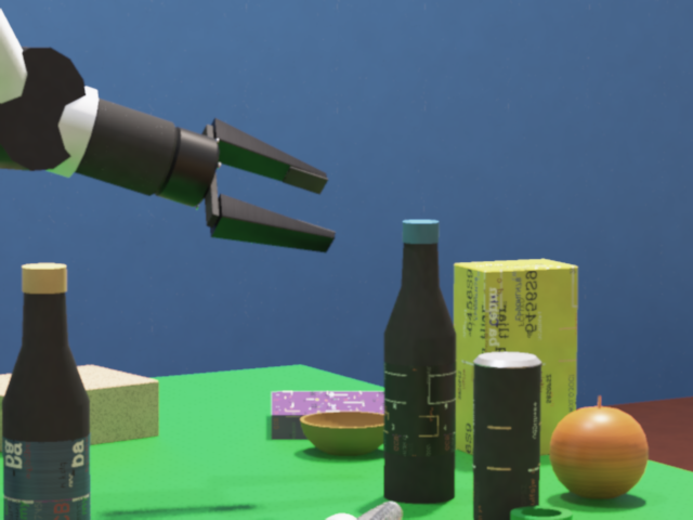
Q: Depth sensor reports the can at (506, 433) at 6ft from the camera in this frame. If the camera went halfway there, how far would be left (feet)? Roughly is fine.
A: 3
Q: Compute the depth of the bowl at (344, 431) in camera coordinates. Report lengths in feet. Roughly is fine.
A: 7
